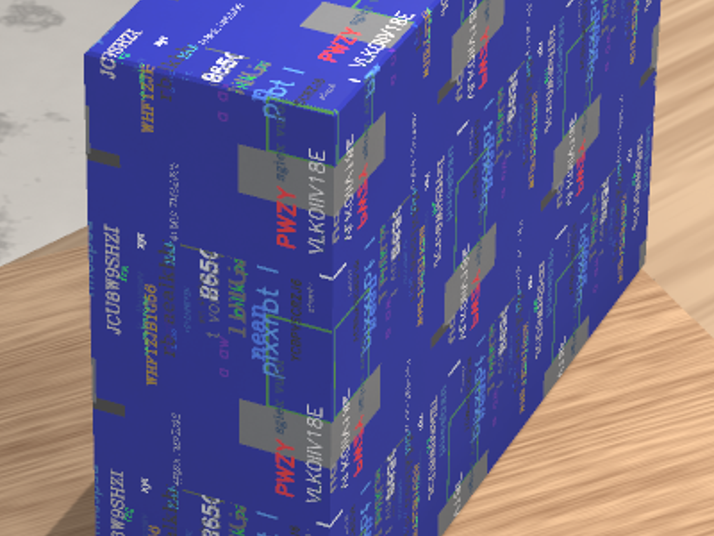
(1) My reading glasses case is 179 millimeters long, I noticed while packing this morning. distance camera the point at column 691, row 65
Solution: The camera sees the point at column 691, row 65 at a depth of 1242 millimeters.
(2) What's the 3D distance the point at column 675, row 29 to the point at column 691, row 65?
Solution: Between the point at column 675, row 29 and the point at column 691, row 65, the distance is 22 millimeters.
